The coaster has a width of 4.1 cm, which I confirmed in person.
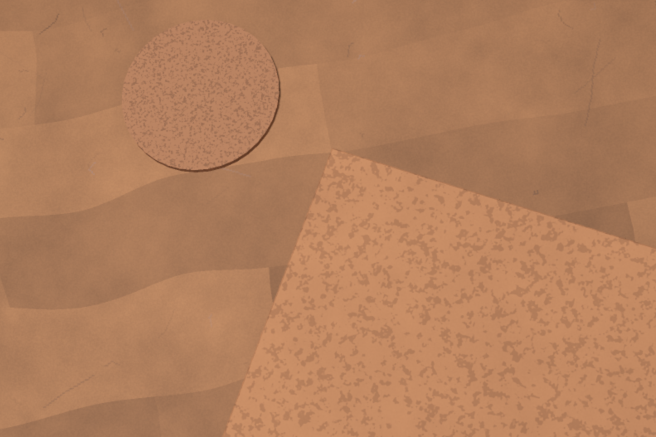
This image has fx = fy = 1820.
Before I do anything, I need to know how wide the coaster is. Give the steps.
Real span ~ 4.1 cm (as stated)
Answer: 4.1 cm
